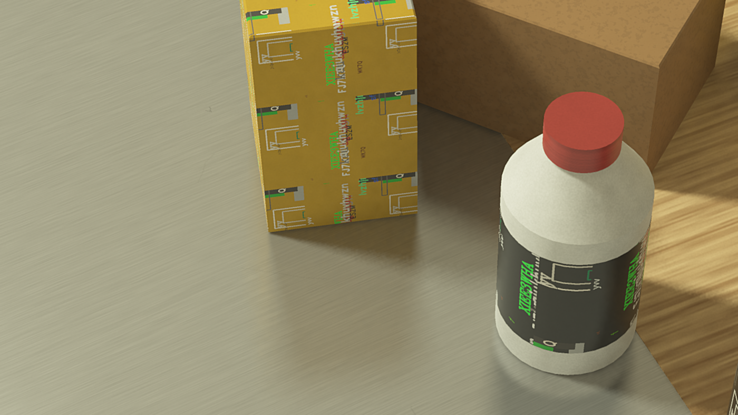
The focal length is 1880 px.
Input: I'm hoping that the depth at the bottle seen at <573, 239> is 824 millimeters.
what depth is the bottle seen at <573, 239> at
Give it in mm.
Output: 713
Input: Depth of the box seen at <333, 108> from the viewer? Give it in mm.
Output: 778
